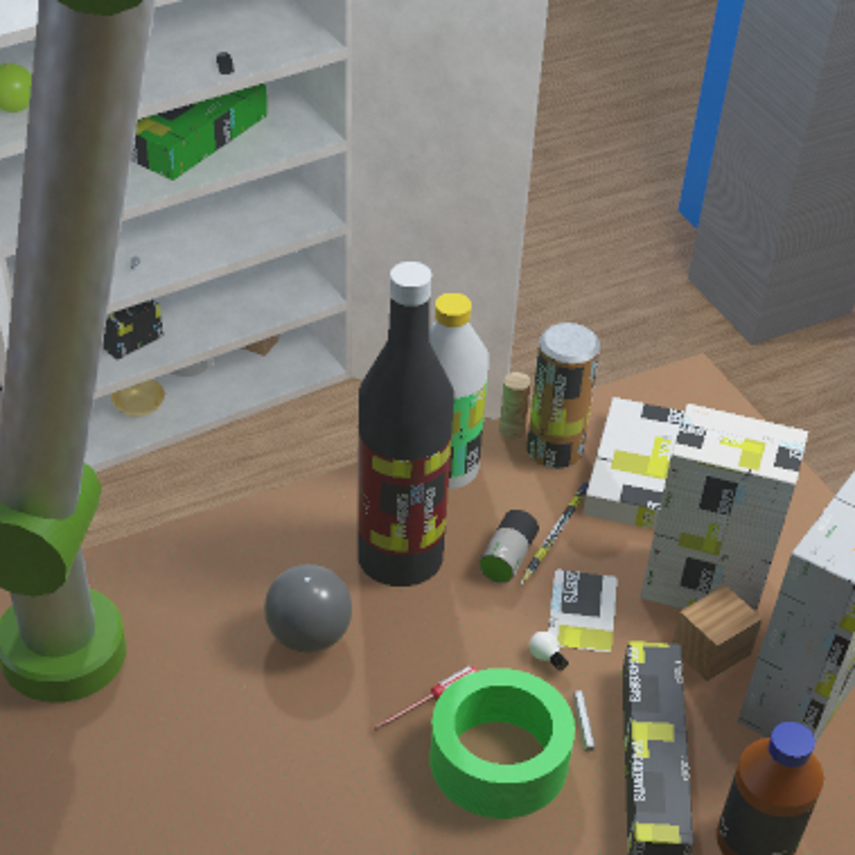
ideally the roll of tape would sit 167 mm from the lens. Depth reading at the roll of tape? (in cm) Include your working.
Actual size ≈ 10.6 cm
Edges: (432, 743), (571, 743)
Size in pixels = 571 - 432 = 139 px
Focal length ≈ 1550 px
Depth = focal length × actual size / size in pixels = 1550 × 10.6 / 139 = 118.2 cm
